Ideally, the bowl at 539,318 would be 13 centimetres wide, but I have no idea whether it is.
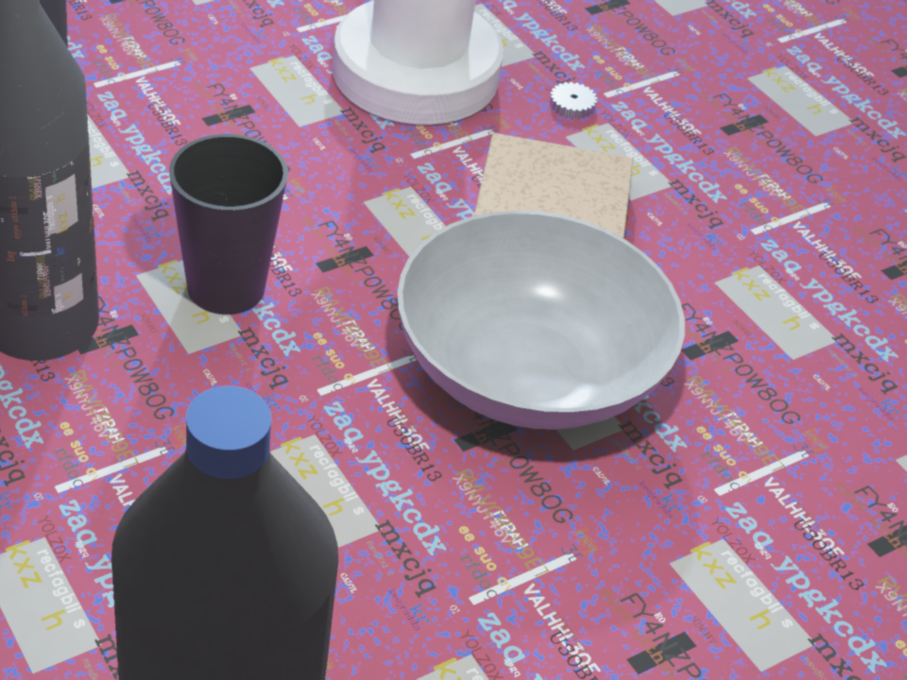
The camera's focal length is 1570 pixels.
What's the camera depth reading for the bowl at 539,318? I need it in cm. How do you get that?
True size ≈ 17.7 cm
Edge pixels: (397, 298), (682, 342)
Apparent size = sqrt((682 - 397)^2 + (342 - 298)^2) = 288 px
Distance from the camera = focal length * true size / apparent size = 1570 * 17.7 / 288 = 96.5 cm
